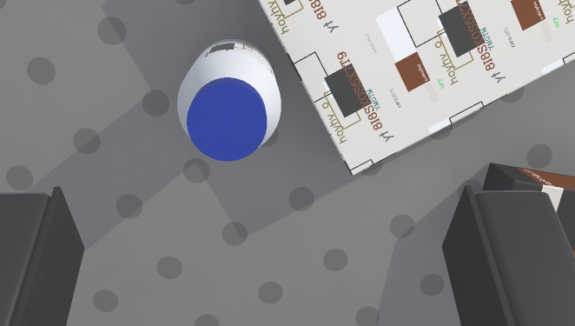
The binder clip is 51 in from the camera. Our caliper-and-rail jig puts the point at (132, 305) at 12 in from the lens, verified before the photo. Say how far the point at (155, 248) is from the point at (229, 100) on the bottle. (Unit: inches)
5.3 in
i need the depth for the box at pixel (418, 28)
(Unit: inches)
9.6 in
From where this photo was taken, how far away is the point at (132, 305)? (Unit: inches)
12 in
